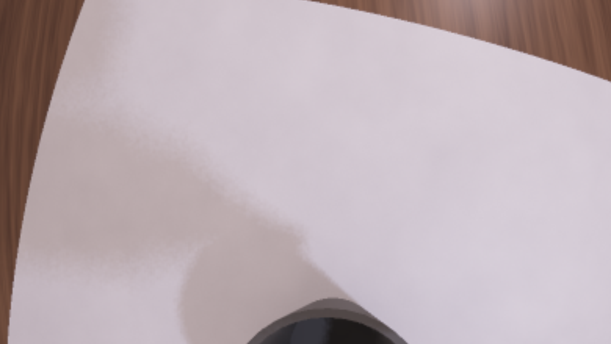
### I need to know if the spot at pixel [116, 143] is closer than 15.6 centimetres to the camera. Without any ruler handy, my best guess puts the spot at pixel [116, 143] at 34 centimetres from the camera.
No.

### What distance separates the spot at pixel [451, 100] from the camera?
22.8 centimetres.

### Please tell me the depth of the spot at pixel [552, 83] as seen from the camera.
22.4 centimetres.

